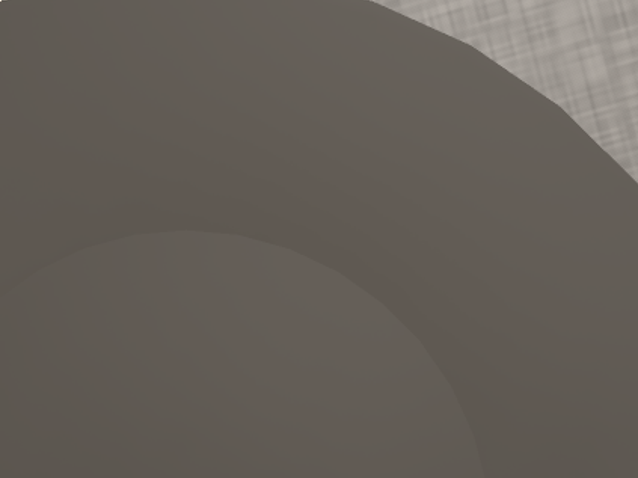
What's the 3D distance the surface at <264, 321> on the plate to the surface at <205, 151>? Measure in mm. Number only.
43
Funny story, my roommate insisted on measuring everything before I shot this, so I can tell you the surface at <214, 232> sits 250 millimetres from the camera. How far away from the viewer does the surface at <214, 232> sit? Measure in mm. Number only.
250
